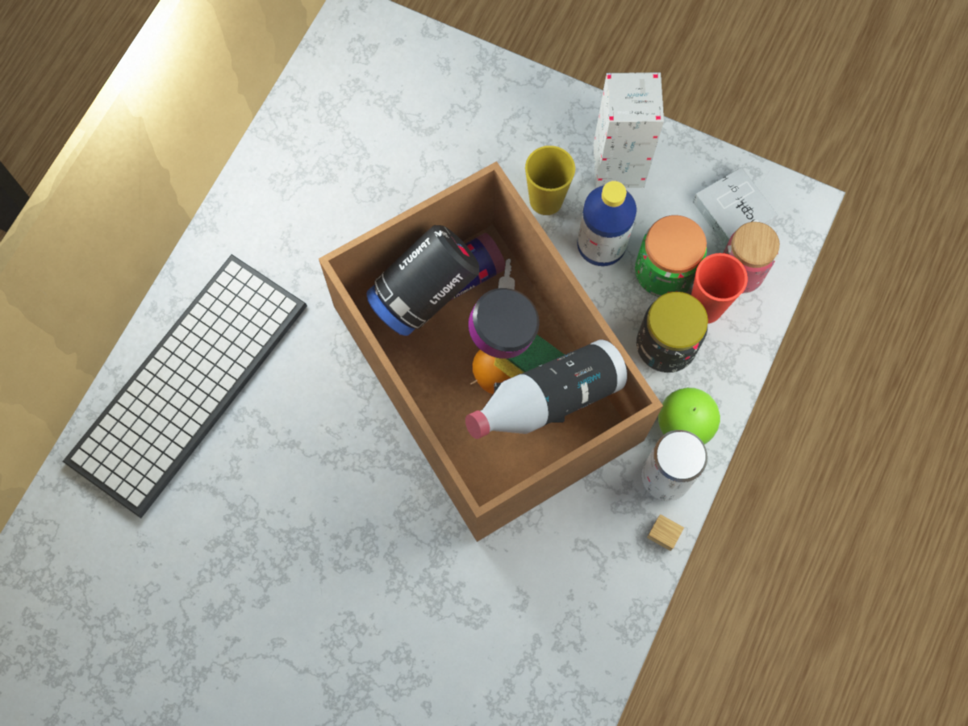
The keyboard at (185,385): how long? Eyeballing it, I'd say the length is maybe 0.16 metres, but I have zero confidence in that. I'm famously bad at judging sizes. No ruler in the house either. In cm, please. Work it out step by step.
Depth ~ 160.2 cm
Endpoints: (102, 489), (267, 278)
Size in the image = sqrt((267 - 102)**2 + (489 - 278)**2) = 268 px
Focal length ~ 1200 px
Real size = depth * size in the image / focal length = 160.2 * 268 / 1200 = 35.8 cm
